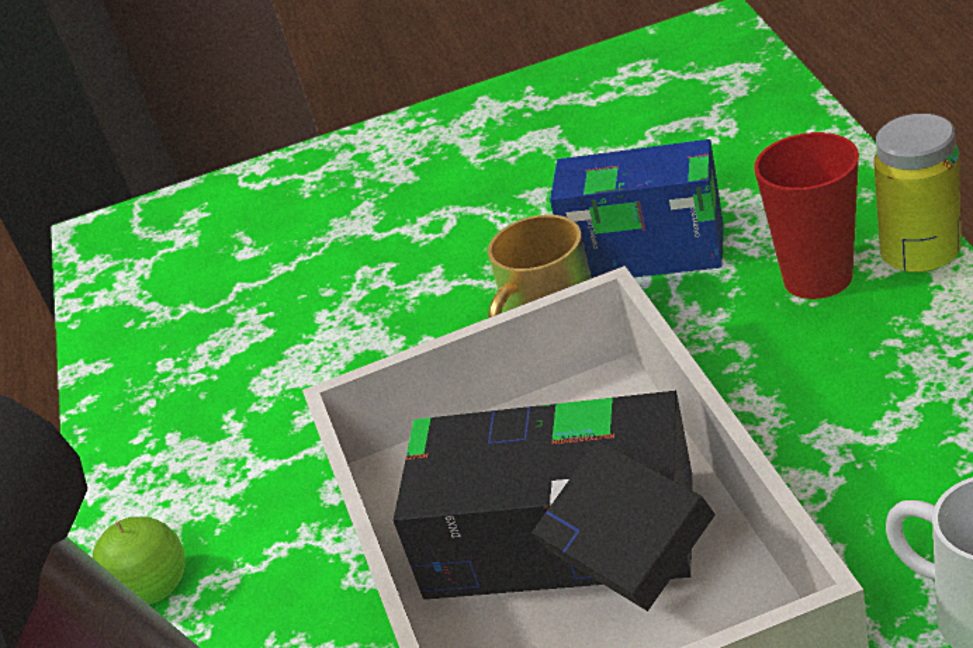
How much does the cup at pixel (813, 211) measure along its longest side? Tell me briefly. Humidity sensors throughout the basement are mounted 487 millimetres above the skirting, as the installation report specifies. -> Somewhere around 125 millimetres.
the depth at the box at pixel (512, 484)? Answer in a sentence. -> The box at pixel (512, 484) sits about 1004 millimetres away.
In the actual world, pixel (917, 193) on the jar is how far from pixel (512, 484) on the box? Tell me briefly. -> approx 396 millimetres
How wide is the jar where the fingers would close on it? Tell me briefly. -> Somewhere near 60 millimetres.
